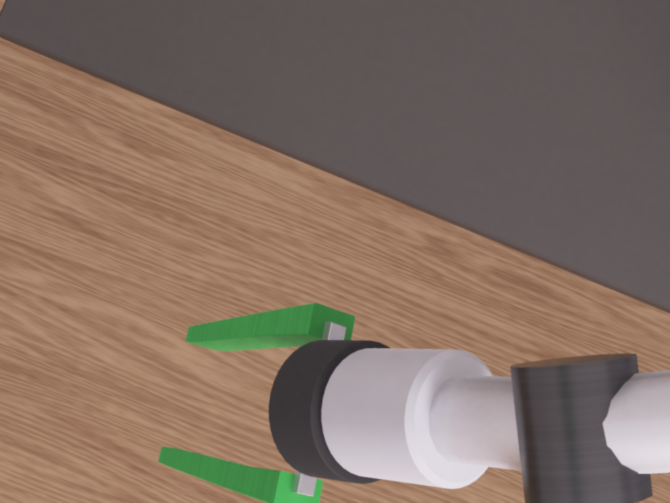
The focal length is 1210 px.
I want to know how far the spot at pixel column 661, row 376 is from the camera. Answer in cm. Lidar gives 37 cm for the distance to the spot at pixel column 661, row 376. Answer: 37 cm
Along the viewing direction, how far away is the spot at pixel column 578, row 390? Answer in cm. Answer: 37 cm
